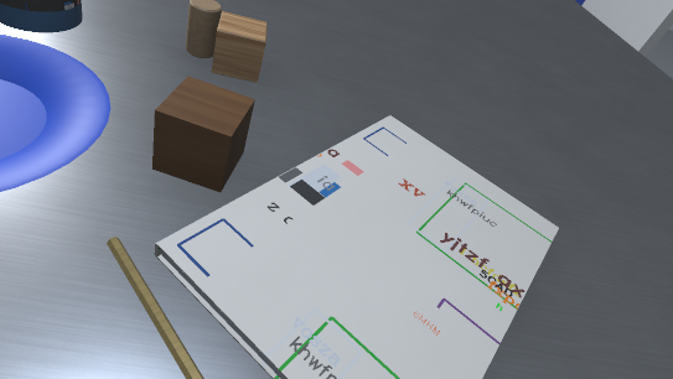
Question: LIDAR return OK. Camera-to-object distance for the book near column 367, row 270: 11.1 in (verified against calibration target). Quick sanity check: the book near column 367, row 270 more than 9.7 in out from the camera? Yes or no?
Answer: yes

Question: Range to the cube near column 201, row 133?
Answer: The cube near column 201, row 133 is at a depth of 10.9 in.

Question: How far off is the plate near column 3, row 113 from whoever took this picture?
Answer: Measured from the camera, the plate near column 3, row 113 is 11.5 in away.

